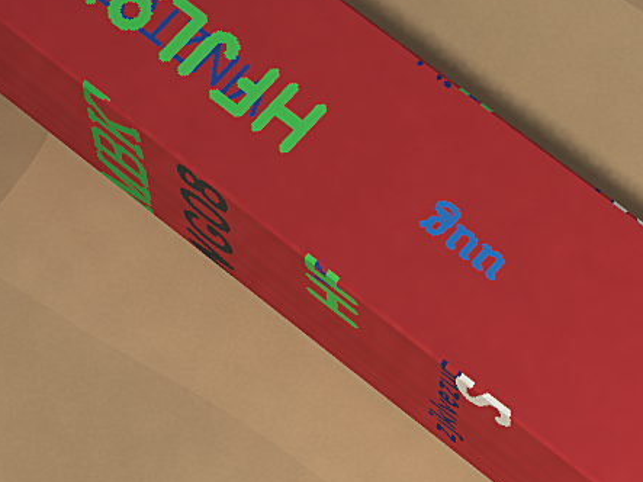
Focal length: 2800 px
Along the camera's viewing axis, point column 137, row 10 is 48.7 cm out.
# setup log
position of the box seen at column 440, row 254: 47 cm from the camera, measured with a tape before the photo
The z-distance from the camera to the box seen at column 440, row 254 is 47 cm.
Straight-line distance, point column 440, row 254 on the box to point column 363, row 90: 3.3 cm.
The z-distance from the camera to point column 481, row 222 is 47.2 cm.
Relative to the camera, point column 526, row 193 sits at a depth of 47.4 cm.
